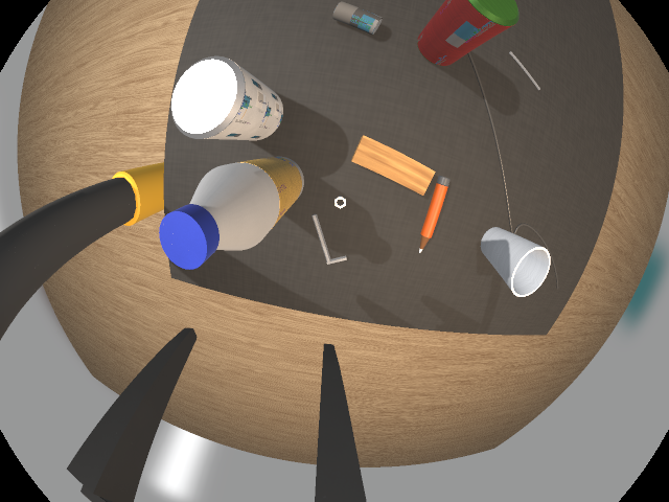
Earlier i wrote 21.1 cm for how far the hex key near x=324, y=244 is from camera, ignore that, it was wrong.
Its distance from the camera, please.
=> 29.5 cm
